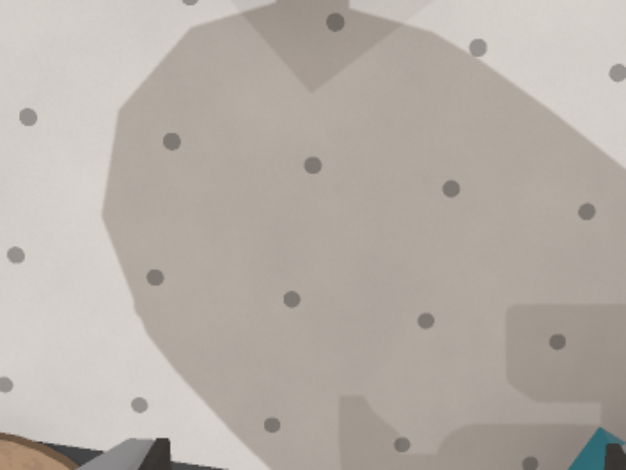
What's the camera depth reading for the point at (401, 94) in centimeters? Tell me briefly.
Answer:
I'd say 20.3 cm.
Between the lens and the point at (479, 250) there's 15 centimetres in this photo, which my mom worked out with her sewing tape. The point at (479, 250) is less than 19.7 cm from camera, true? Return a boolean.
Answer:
True
